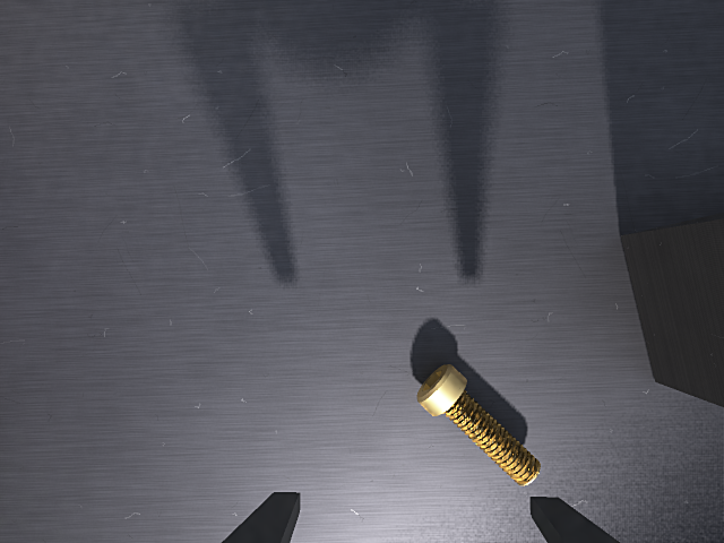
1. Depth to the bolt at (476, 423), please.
~6 in
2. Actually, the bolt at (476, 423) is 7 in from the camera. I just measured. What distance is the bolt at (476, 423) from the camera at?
7 in
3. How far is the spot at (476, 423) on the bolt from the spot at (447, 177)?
~4 in
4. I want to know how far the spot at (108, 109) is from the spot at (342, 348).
~6 in
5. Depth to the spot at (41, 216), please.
~8 in
